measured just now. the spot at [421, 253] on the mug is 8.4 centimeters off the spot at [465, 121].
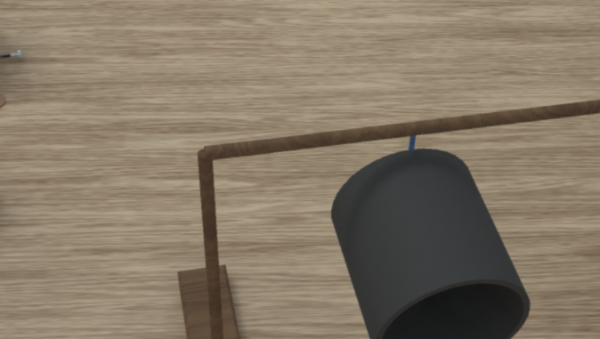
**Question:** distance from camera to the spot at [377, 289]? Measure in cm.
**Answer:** 48.7 cm.

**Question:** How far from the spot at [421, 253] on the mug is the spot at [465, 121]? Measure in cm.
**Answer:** 8.4 cm.

